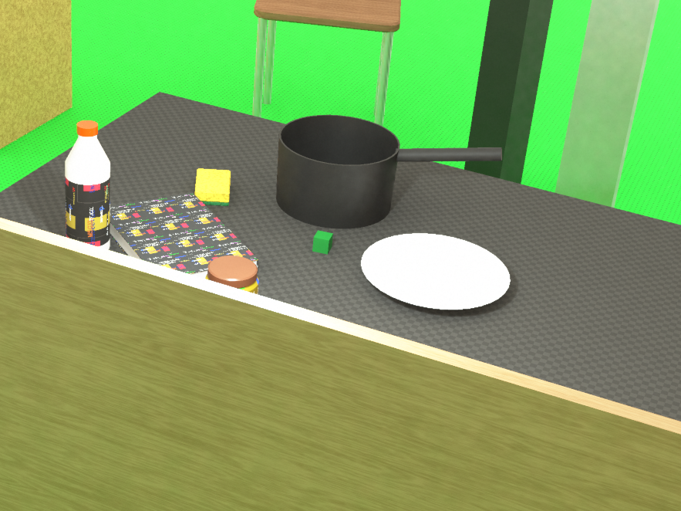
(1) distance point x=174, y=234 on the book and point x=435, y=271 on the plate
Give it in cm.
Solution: 40cm.
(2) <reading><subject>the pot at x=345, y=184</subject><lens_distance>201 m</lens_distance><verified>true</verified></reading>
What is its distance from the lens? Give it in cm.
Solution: That 201 m doesn't fit this picture. I'd estimate 201cm.
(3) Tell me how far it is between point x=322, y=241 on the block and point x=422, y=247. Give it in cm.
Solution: 16cm.
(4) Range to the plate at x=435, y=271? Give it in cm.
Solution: 195cm.
